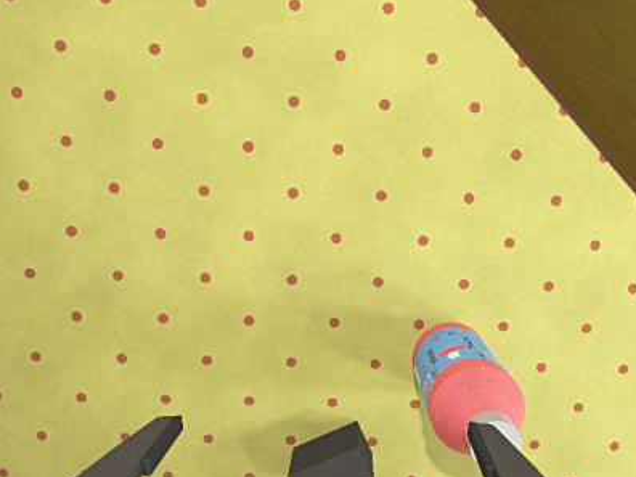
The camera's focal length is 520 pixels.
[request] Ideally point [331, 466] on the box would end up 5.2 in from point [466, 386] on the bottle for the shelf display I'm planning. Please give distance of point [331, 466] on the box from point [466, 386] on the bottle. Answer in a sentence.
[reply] As the crow flies, point [331, 466] on the box to point [466, 386] on the bottle is 5.6 in.
